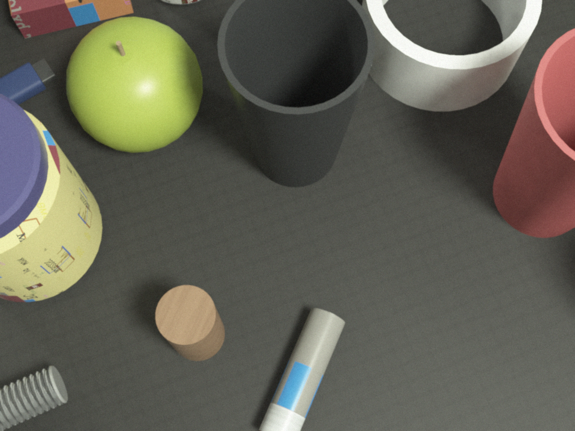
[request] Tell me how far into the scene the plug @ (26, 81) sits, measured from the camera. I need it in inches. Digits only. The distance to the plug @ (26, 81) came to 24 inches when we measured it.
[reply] 24
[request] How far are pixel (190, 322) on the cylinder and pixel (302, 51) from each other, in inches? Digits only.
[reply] 7.7
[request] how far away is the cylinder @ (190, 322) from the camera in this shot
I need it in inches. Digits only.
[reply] 19.4
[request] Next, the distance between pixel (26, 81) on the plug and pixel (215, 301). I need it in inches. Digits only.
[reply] 8.9
